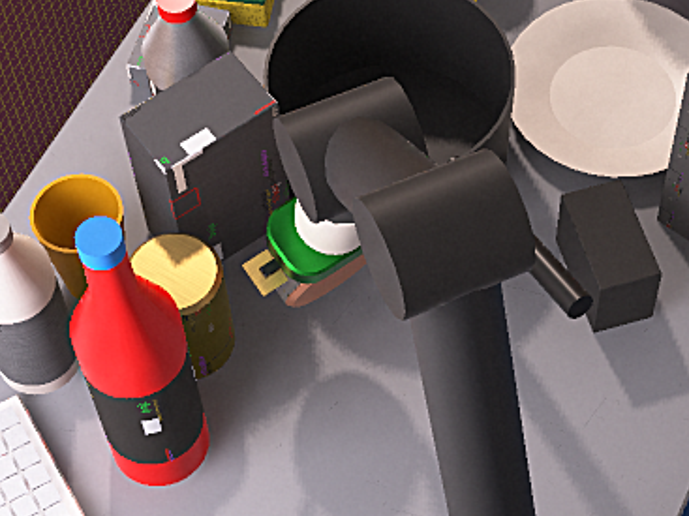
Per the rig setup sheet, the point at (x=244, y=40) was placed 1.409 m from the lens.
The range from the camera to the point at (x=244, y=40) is 1.409 m.
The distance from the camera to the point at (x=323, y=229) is 1.05 m.
